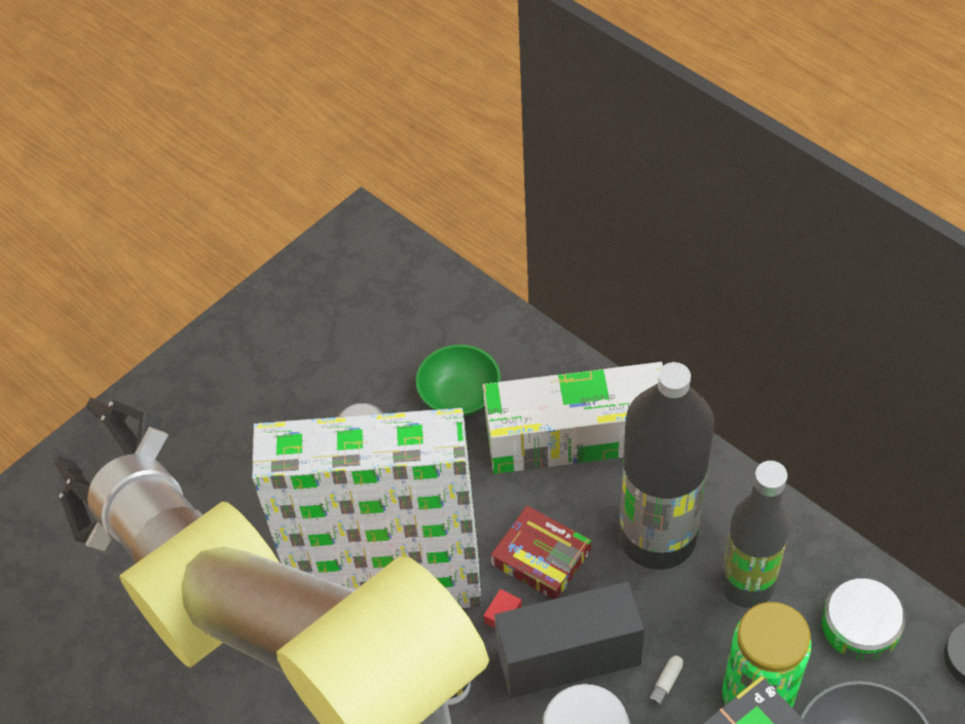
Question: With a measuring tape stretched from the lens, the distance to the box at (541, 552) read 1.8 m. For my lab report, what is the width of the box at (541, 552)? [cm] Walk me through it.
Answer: Depth ≈ 180.0 cm (from the question)
Edge pixels: (506, 533), (574, 571)
Span in pixels = √((574 - 506)² + (571 - 533)²) = 78 px
Focal length ≈ 1500 px
Physical span = depth · span in pixels / focal length = 180.0 · 78 / 1500 = 9.4 cm
